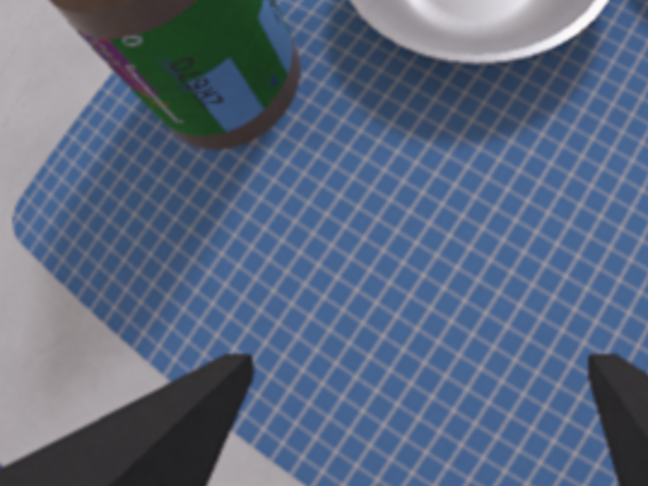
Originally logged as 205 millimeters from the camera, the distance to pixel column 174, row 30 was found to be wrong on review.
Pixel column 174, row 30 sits 204 millimeters from the camera.
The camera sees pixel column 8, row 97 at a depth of 327 millimeters.
